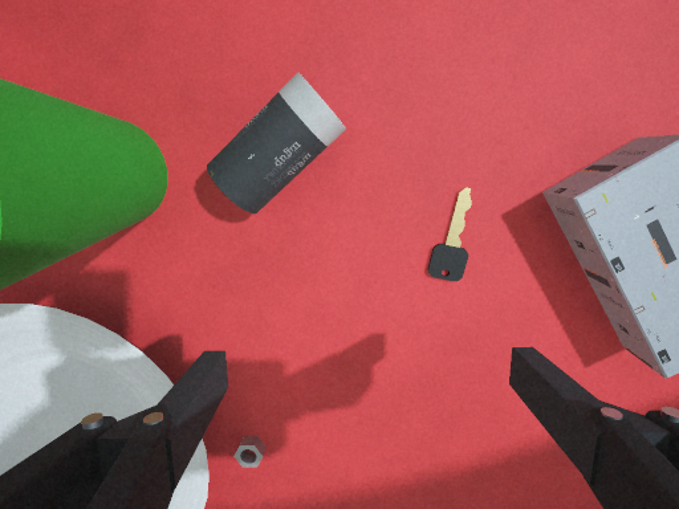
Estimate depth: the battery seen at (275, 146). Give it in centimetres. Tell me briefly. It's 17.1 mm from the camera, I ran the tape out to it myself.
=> Roughly 17.1 cm. The 17.1 mm figure must have the wrong number or unit.
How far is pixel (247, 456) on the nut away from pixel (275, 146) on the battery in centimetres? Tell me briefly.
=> Roughly 19.3 cm in a straight line.
